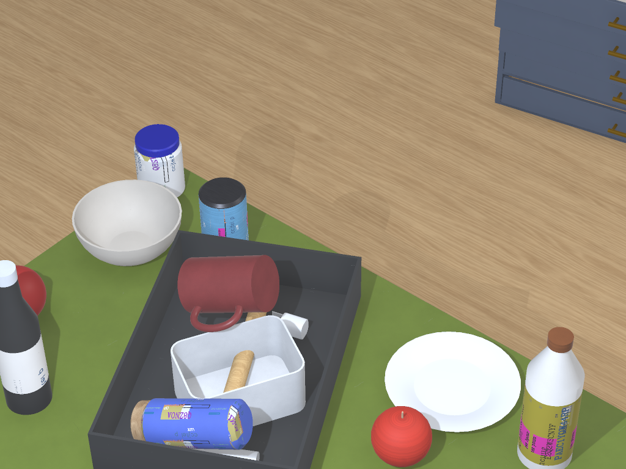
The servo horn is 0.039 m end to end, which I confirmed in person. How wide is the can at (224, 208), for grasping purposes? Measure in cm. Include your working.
Distance from the camera ~ 208.9 cm
Opposite edges: (200, 210), (246, 208)
Size in pixels = sqrt((246 - 200)**2 + (210 - 208)**2) = 46 px
Focal length ~ 1510 px
Real size = distance from the camera * size in pixels / focal length = 208.9 * 46 / 1510 = 6.4 cm
